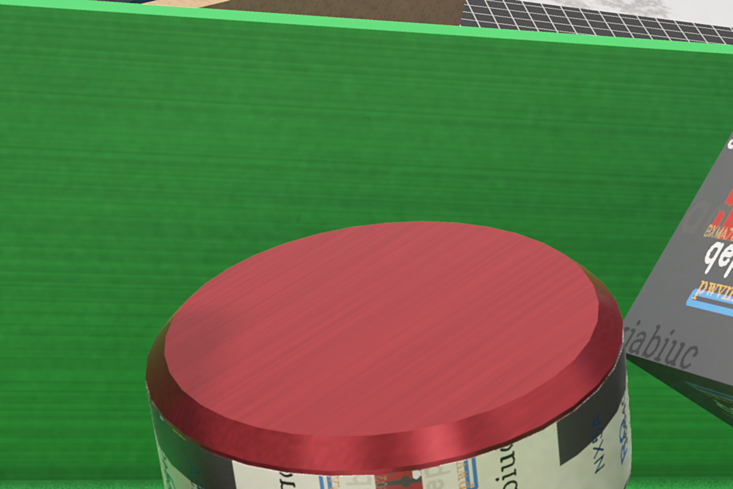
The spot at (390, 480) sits 34.7 cm from the camera.
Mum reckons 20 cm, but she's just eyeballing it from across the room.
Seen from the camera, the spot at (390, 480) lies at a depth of 34.7 cm.
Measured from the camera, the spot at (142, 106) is 46 cm away.
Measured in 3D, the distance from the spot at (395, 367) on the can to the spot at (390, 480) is 2.6 cm.
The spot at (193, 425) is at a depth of 36.2 cm.
